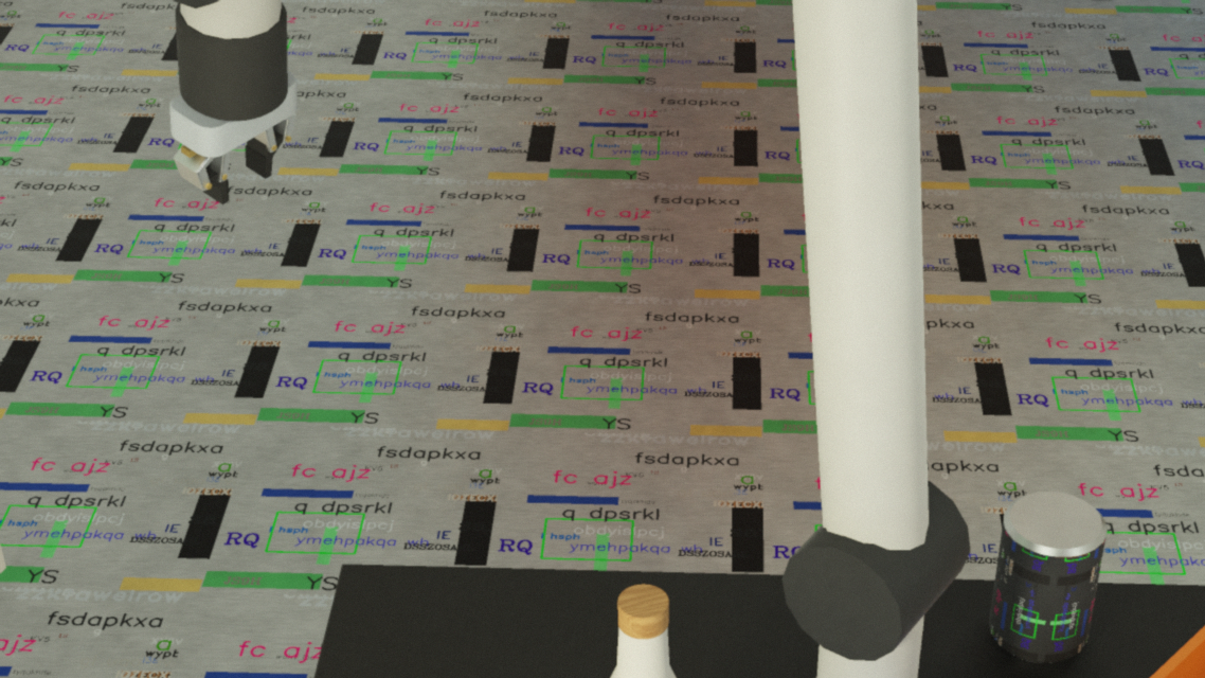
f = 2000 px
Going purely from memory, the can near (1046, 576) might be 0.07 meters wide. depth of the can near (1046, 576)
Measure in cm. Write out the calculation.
True size ~ 7.1 cm
Opposite edges: (997, 569), (1096, 585)
Apparent size = sqrt((1096 - 997)**2 + (585 - 569)**2) = 100 px
Depth = focal length * true size / apparent size = 2000 * 7.1 / 100 = 142.0 cm
